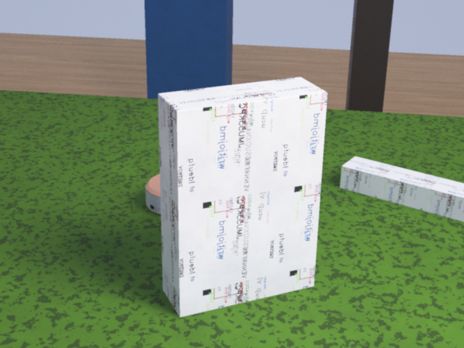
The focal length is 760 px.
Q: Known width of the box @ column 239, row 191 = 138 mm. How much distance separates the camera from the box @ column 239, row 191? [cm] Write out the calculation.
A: Actual span = 13.8 cm (from the question)
Endpoints: (161, 199), (320, 195)
Span in the image = √((320 − 161)² + (199 − 195)²) = 159 px
Distance = focal length × actual span / span in the image = 760 × 13.8 / 159 = 66.0 cm
